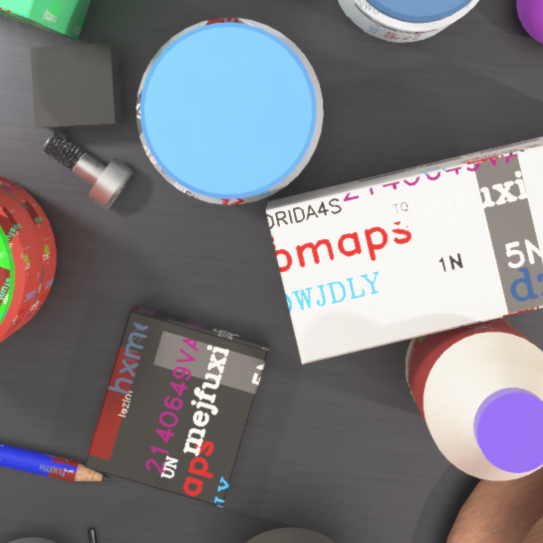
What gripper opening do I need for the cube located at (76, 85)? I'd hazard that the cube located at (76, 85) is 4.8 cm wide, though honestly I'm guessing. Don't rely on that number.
3.9 cm
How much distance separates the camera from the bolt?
77.6 cm
